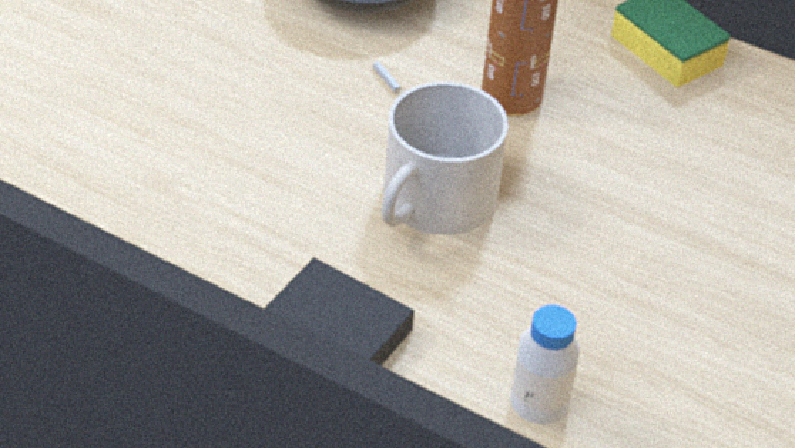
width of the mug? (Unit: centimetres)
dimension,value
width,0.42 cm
That 0.42 cm doesn't fit this picture. I'd estimate 9 cm.
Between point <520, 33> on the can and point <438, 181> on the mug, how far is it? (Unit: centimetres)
16 cm
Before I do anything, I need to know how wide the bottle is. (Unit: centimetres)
It's about 4 cm across.
